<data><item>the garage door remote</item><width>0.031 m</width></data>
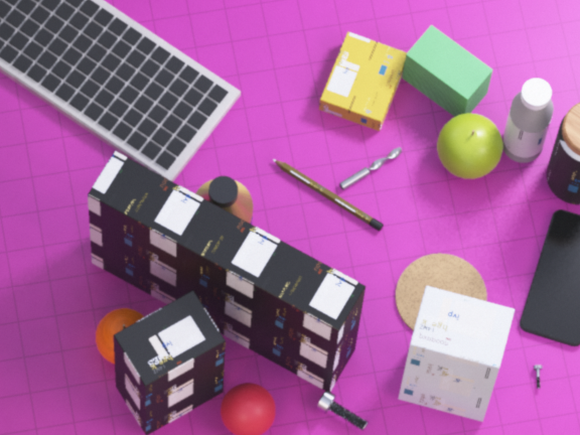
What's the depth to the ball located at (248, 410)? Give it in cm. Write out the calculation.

Physical size ≈ 5.6 cm
Opposite edges: (229, 391), (267, 429)
Size in pixels = √((267 - 229)² + (429 - 391)²) = 54 px
Focal length ≈ 3210 px
Distance = focal length × physical size / size in pixels = 3210 × 5.6 / 54 = 332.9 cm
